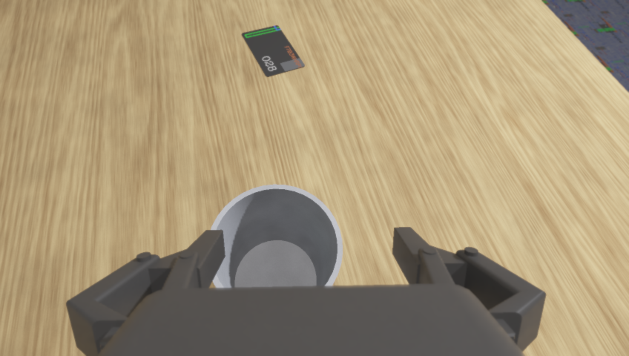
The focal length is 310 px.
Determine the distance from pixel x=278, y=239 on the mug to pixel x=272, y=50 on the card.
~254 mm
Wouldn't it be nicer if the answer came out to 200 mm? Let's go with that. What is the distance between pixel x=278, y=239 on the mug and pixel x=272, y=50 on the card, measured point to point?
~254 mm
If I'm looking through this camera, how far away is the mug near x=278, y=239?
~280 mm
